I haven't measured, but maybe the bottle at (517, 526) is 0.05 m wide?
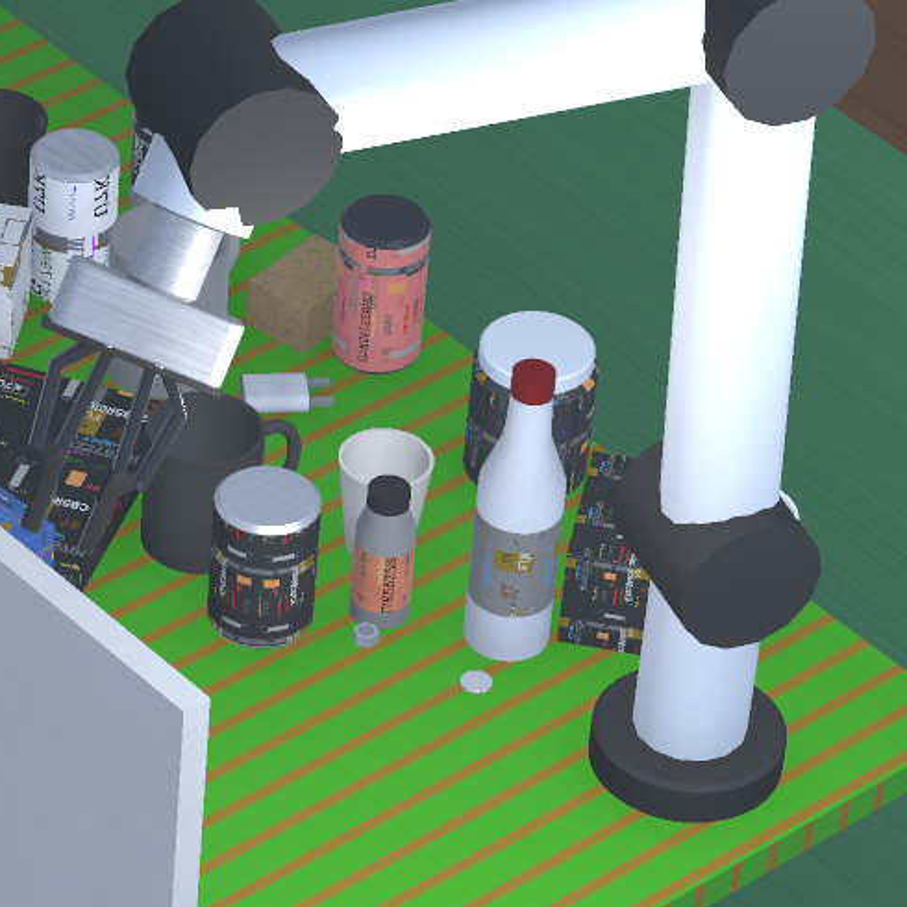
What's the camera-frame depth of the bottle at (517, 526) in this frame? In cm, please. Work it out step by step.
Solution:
Physical span ≈ 5.9 cm
Edges: (475, 505), (562, 514)
Apparent span = √((562 - 475)² + (514 - 505)²) = 87 px
Focal length ≈ 5650 px
Depth = focal length · physical span / apparent span = 5650 · 5.9 / 87 = 383.2 cm
